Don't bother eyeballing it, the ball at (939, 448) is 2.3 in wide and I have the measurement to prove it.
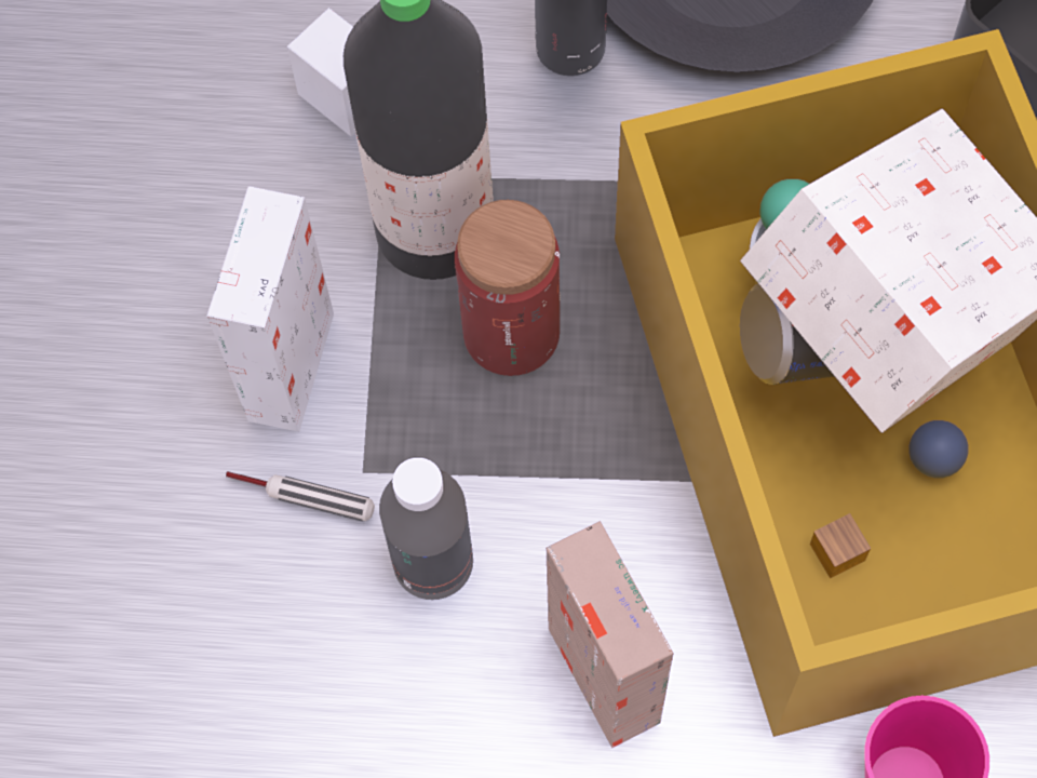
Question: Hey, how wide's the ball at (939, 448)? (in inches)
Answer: 2.3

